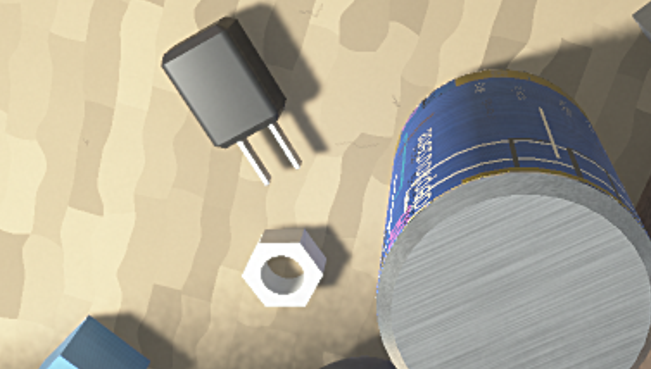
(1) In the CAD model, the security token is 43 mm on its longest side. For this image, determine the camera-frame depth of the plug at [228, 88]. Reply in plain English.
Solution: Measured from the camera, the plug at [228, 88] is 306 mm away.
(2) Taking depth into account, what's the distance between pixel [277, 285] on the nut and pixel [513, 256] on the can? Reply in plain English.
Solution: The straight-line distance between pixel [277, 285] on the nut and pixel [513, 256] on the can is 143 mm.
